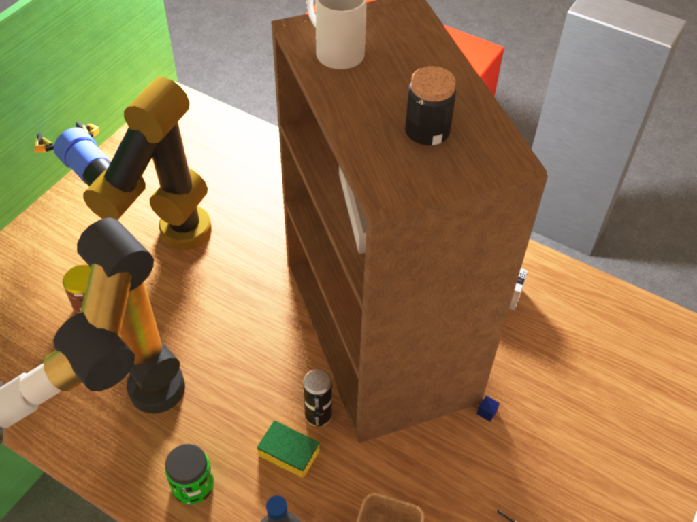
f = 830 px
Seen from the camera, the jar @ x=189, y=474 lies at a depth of 1.44 meters.
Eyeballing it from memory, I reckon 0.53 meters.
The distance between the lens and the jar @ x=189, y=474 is 1.44 meters.
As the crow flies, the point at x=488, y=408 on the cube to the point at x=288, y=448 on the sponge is 0.39 meters.
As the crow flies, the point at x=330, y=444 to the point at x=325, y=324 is 0.27 meters.
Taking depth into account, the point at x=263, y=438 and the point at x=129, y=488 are 0.26 meters apart.
